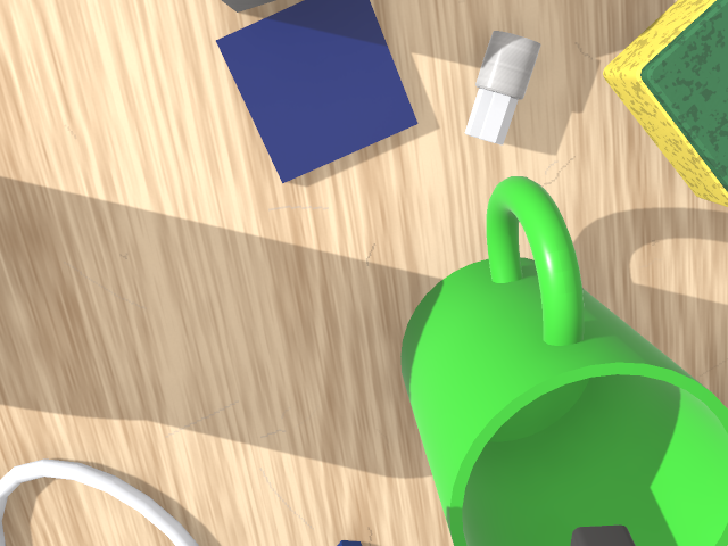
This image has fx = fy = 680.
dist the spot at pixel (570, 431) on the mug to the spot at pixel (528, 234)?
~109 mm
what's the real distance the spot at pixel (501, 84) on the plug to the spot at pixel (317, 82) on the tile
~57 mm
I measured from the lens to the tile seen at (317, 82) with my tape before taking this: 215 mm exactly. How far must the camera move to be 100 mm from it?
115 mm
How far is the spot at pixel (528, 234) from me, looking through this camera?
~168 mm
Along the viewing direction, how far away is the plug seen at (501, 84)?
~210 mm
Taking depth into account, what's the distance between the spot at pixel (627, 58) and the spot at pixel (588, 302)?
~78 mm
